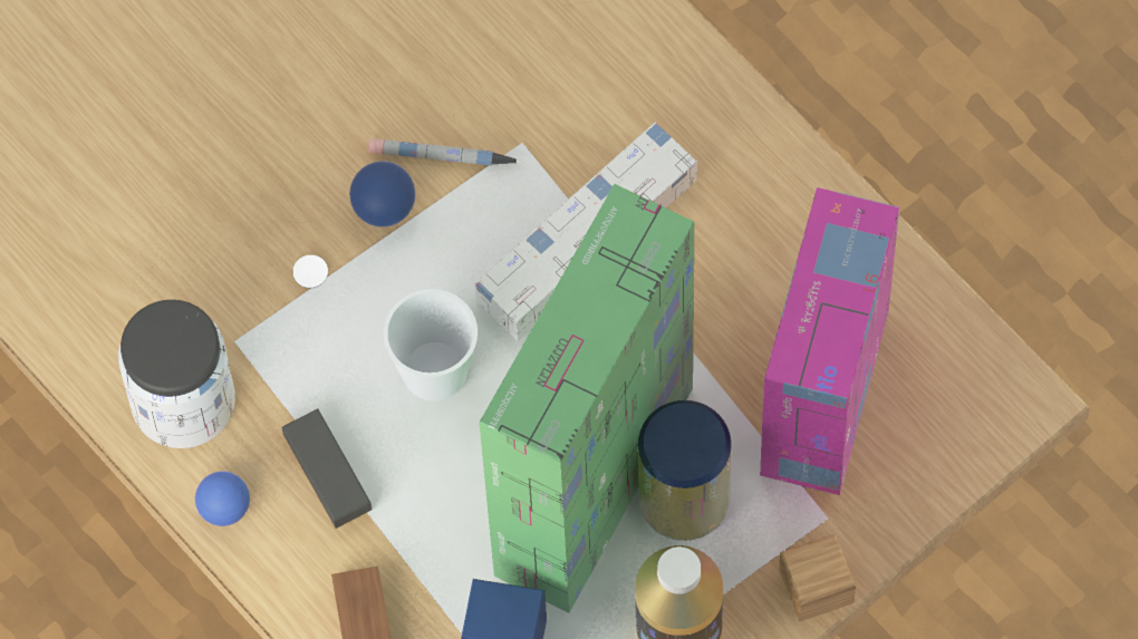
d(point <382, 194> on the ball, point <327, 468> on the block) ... 0.21 m
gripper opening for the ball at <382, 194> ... 0.05 m
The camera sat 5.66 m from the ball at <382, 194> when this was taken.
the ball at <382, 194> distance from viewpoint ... 5.66 m
